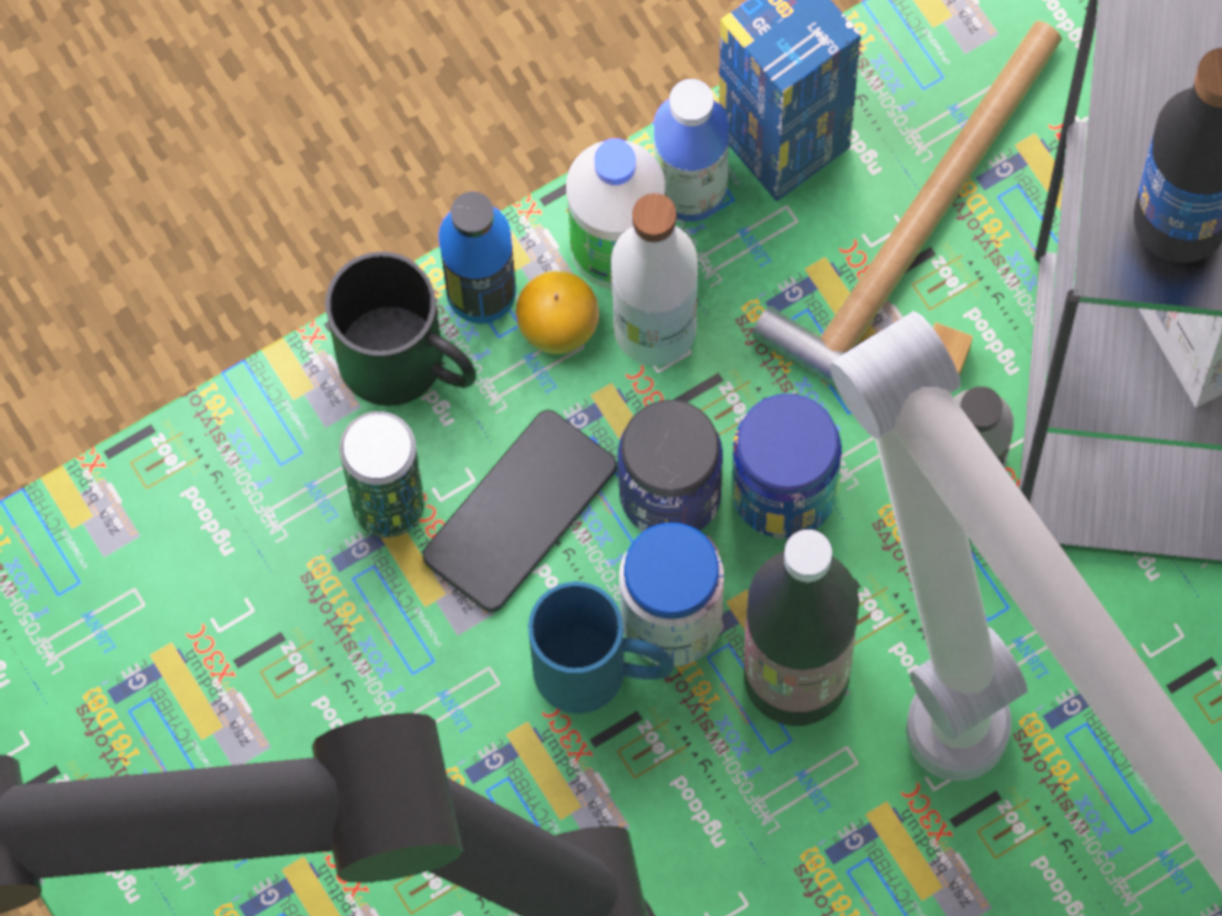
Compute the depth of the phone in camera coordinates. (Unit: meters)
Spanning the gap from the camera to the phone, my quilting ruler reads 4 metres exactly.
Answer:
4
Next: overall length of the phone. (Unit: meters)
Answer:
0.2
